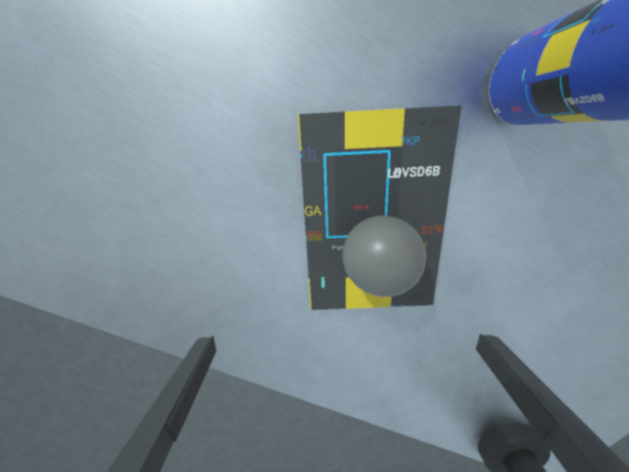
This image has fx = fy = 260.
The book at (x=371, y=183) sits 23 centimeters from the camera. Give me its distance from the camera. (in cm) 23 cm
